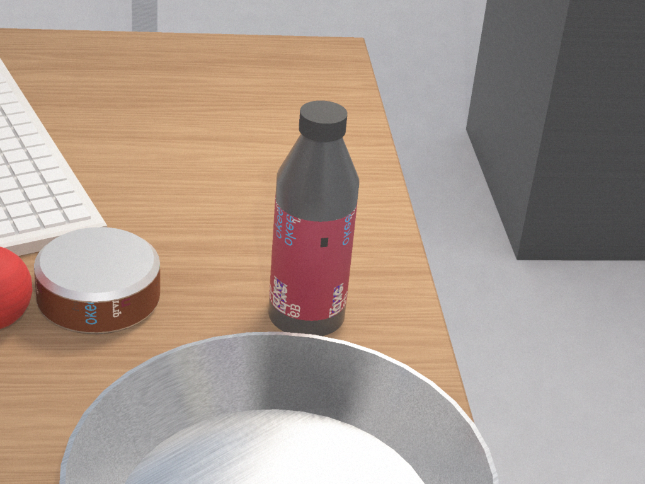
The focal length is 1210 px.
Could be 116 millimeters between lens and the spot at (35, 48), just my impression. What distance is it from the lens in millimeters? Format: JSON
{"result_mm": 1155}
